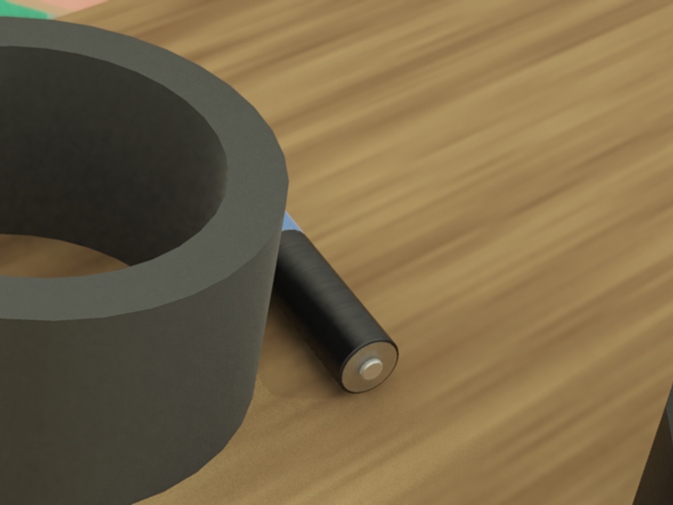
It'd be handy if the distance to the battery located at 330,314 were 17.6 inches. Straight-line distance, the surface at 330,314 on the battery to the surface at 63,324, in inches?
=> The Euclidean distance from the surface at 330,314 on the battery to the surface at 63,324 measures 3.2 inches.
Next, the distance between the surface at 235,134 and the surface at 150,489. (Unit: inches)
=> Measured point to point, the surface at 235,134 and the surface at 150,489 are 2.8 inches apart.
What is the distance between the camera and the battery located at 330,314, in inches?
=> The depth of the battery located at 330,314 is 16.2 inches.
